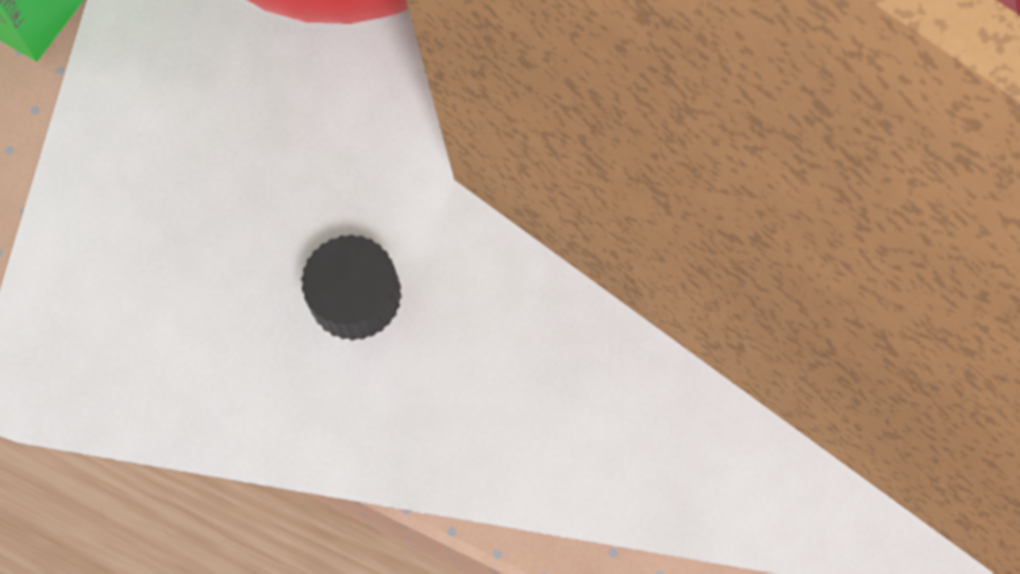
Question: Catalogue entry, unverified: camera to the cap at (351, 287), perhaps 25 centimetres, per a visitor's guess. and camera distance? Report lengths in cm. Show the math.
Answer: Actual size: about 2.0 cm
Edges: (309, 308), (394, 266)
Size in the image = sqrt((394 - 309)^2 + (308 - 266)^2) = 95 px
Focal length: about 2370 px
Distance = focal length * actual size / size in the image = 2370 * 2.0 / 95 = 49.9 cm
